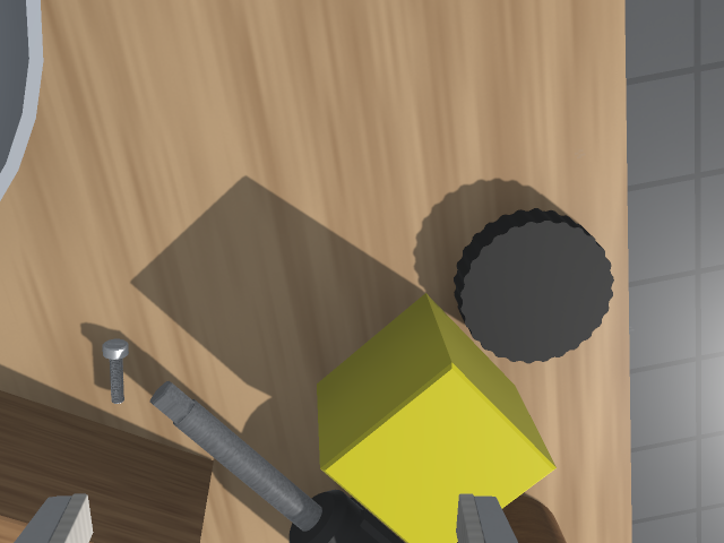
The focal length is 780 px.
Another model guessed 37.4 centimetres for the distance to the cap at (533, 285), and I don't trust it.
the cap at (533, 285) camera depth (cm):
23.3
